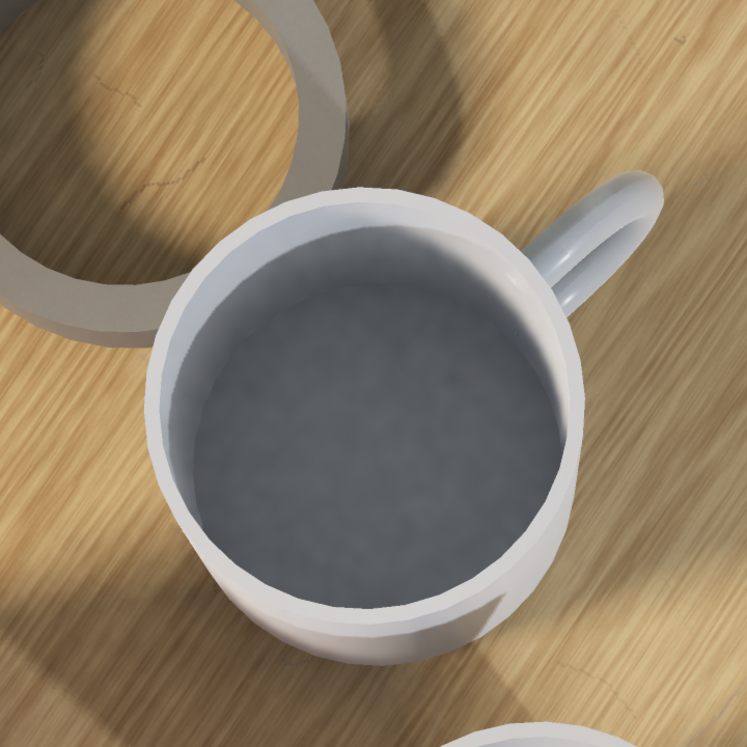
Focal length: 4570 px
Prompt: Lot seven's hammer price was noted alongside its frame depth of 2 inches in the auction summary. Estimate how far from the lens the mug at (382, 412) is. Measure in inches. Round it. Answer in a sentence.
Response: Measured from the camera, the mug at (382, 412) is 40 inches away.

